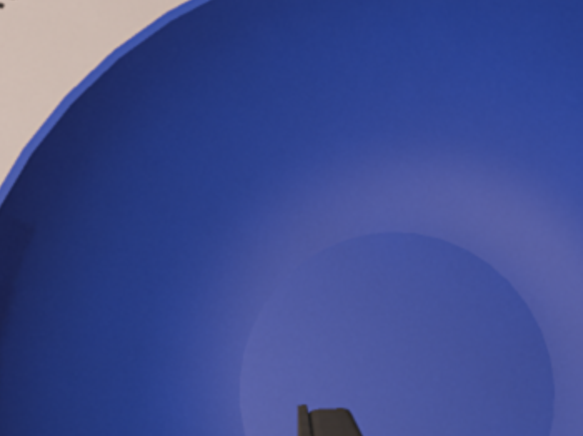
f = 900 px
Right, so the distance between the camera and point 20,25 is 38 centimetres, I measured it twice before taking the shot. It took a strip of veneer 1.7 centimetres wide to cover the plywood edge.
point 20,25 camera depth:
38 centimetres
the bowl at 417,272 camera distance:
29.2 centimetres
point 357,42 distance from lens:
28.7 centimetres
